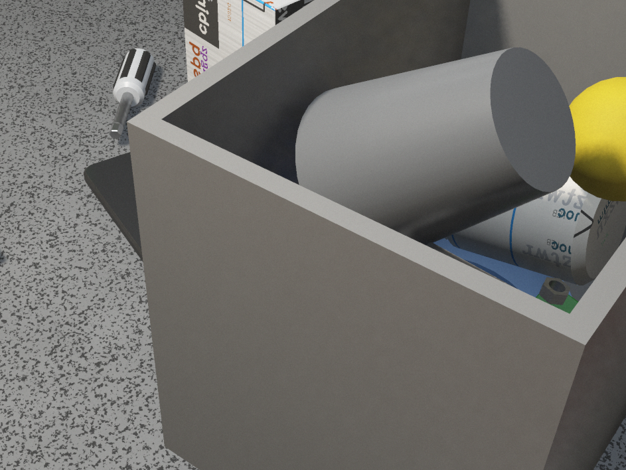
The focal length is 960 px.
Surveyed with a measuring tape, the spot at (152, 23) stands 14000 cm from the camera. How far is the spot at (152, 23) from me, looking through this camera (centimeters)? I think there's been a mix-up: it looks like 88.8 cm, not 14000 cm.
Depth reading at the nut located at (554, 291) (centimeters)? 48 cm
